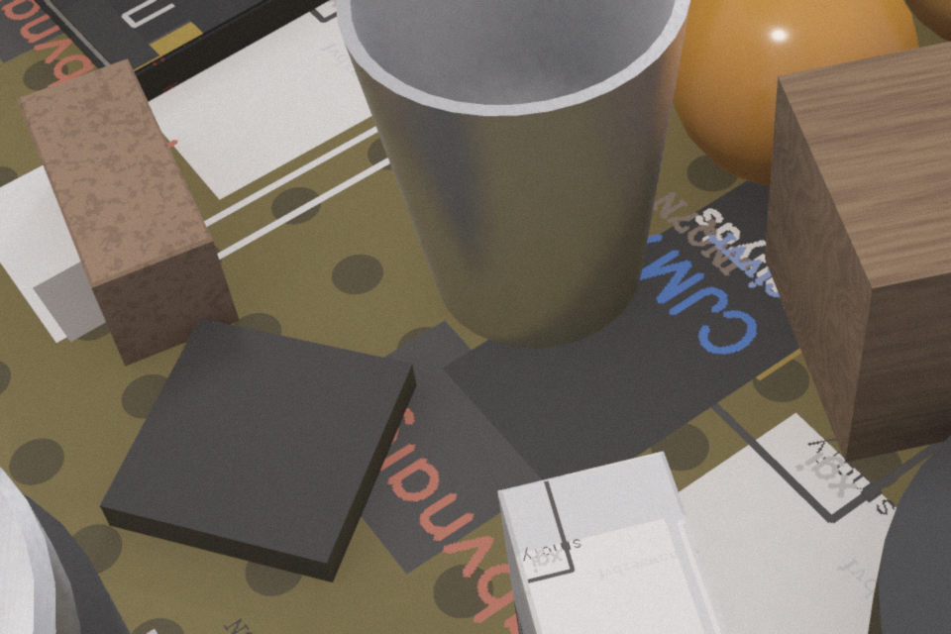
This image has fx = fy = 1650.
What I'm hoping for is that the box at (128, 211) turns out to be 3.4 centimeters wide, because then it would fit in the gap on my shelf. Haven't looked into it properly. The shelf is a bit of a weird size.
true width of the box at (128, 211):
3 centimeters.
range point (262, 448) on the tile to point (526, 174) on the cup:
9.3 centimeters.
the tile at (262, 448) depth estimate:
38 centimeters.
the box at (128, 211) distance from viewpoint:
39.8 centimeters.
